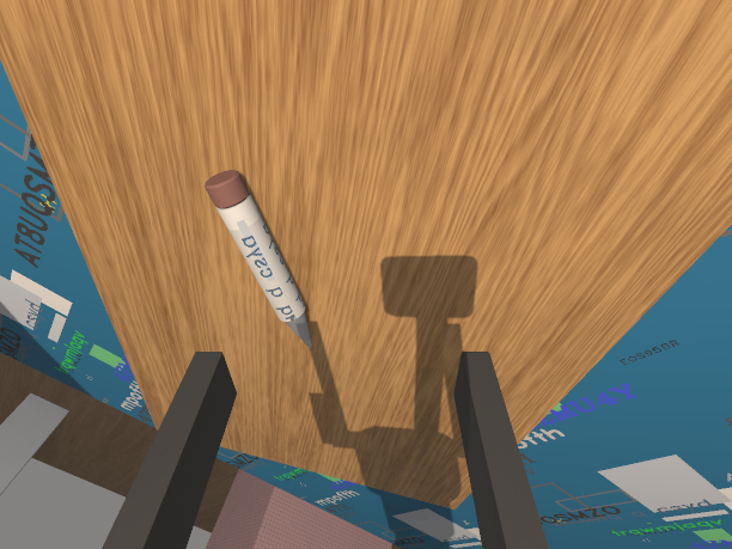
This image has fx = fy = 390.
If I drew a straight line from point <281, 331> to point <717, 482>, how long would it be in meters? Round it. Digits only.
0.32

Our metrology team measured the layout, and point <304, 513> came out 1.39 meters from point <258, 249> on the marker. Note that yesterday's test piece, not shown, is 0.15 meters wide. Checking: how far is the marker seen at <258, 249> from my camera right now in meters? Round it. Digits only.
0.19

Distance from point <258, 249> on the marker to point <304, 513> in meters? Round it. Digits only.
1.39

